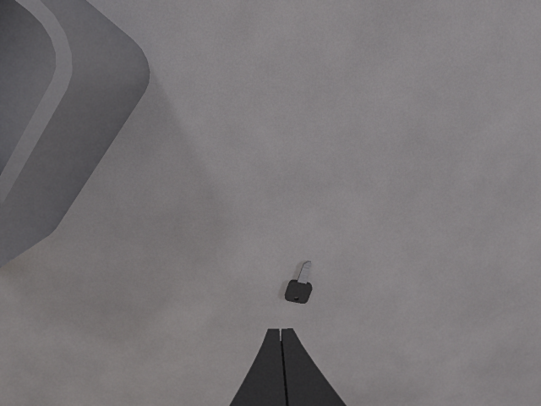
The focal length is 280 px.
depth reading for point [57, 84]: 10cm
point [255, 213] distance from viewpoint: 19cm
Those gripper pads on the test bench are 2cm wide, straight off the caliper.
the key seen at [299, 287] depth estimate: 21cm
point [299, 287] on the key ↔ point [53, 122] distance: 18cm
